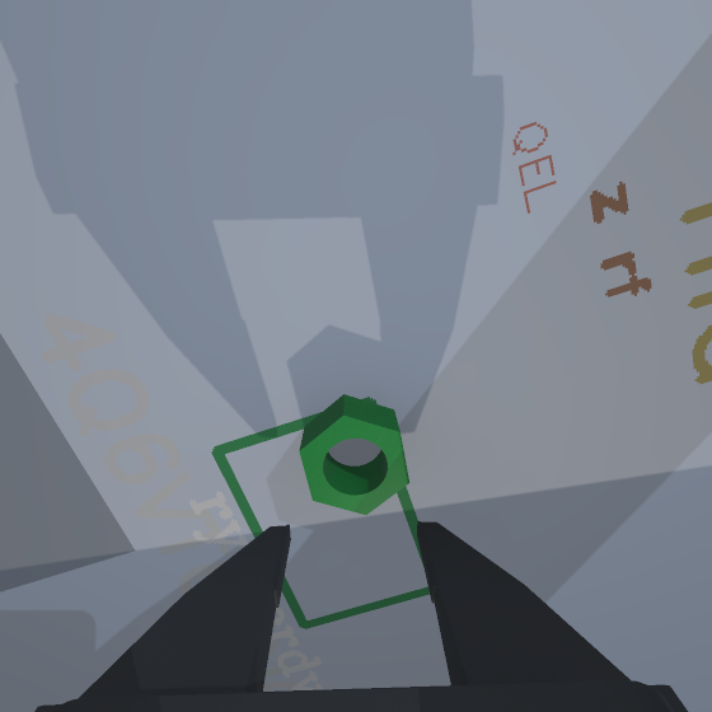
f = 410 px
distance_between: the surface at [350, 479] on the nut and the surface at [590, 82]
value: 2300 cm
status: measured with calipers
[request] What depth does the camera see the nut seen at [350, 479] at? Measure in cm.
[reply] about 11.2 cm
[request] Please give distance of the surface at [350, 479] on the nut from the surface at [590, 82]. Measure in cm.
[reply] About 11.2 cm, going by the photo. Is 2300 cm a typo?
